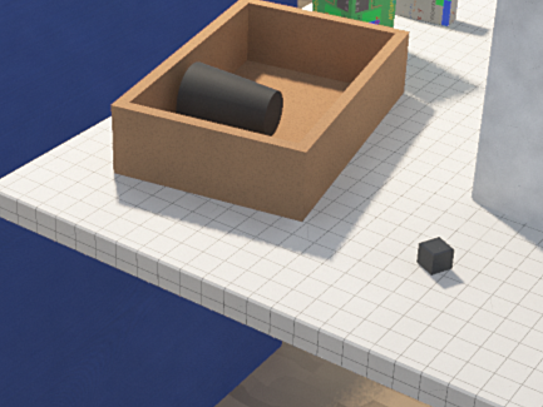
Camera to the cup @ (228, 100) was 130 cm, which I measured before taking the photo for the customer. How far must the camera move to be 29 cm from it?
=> Going by the figure you gave, it's 101 cm.
